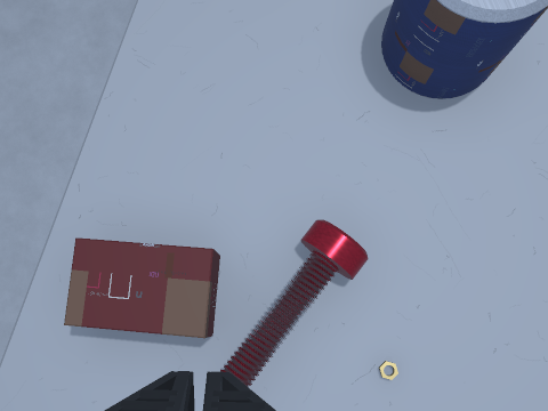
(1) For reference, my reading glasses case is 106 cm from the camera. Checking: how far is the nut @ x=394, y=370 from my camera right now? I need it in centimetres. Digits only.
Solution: 36
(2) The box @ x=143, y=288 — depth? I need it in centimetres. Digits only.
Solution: 33
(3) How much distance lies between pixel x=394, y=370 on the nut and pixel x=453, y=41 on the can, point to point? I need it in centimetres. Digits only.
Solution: 19
